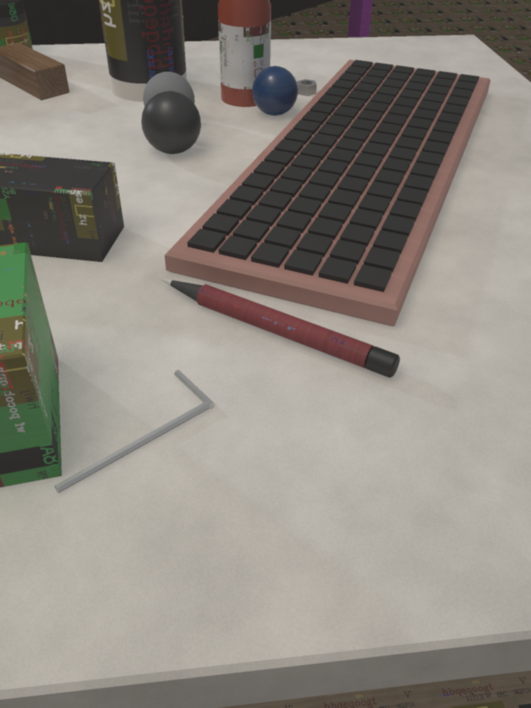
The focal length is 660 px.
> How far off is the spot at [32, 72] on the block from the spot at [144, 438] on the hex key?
Just about 41.1 centimeters.
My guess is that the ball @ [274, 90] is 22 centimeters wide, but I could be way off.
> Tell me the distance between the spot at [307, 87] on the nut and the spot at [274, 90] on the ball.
Around 6.8 centimeters, point to point.
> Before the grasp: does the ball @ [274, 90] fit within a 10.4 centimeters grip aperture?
yes
